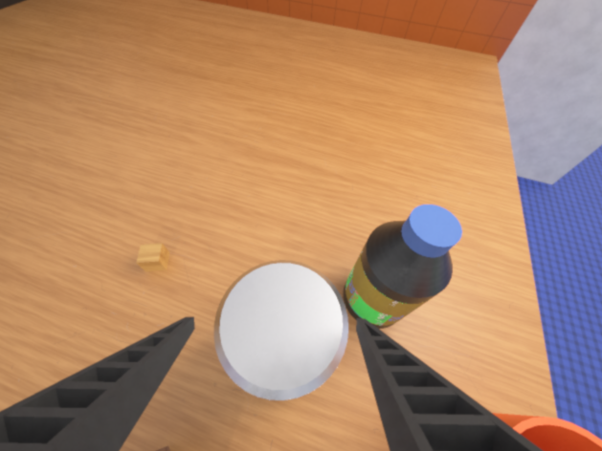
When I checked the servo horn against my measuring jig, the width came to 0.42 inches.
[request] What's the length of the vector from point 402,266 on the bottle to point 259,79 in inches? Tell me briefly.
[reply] The distance from point 402,266 on the bottle to point 259,79 is 18 inches.
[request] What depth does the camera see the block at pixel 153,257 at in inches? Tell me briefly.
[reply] The depth of the block at pixel 153,257 is 10 inches.
